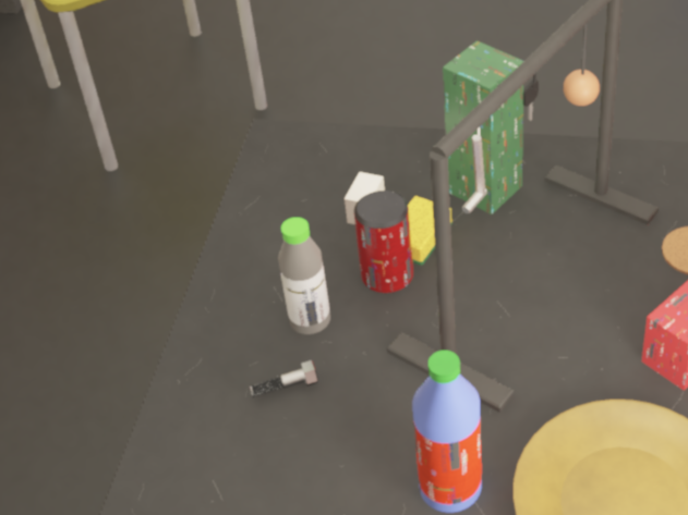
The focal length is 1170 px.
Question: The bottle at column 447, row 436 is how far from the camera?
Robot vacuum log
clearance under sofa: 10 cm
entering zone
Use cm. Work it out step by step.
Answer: Physical size ≈ 6.5 cm
Edges: (414, 432), (480, 430)
Size in pixels = √((480 - 414)² + (432 - 430)²) = 66 px
Distance = focal length × physical size / size in pixels = 1170 × 6.5 / 66 = 115.2 cm
